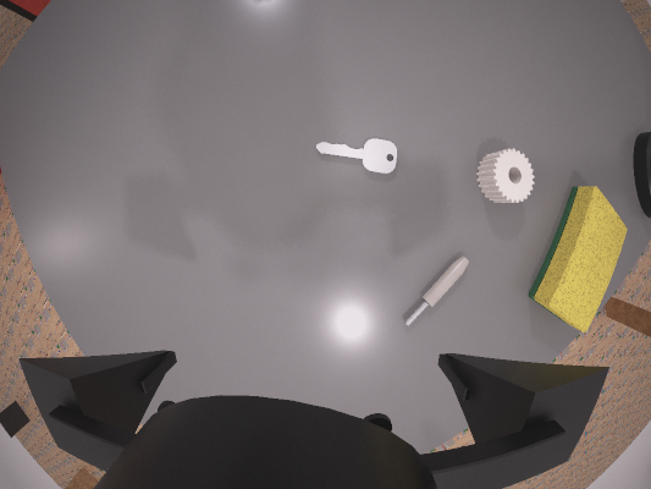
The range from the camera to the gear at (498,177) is 13.1 cm.
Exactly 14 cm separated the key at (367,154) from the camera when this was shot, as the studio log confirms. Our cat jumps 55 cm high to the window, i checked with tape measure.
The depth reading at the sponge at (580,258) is 12.6 cm.
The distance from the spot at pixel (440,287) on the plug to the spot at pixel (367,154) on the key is 8.1 cm.
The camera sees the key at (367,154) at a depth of 14 cm.
